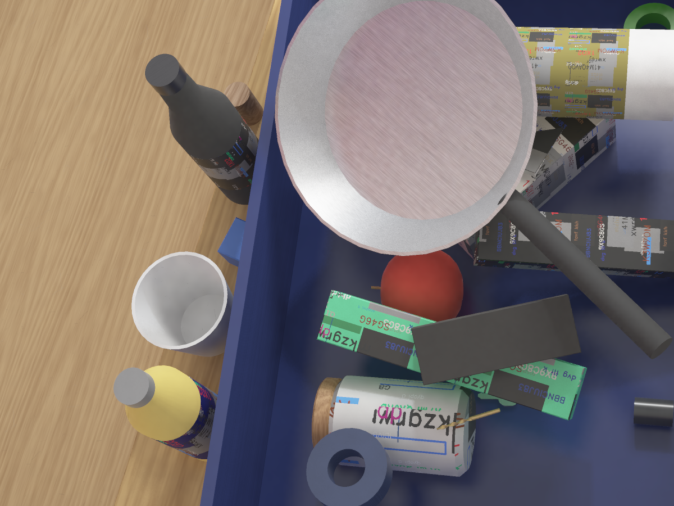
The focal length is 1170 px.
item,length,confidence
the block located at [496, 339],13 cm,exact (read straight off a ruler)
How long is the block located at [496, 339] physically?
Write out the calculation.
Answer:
Actual span ≈ 13.0 cm (as stated)
Answer: 13.0 cm
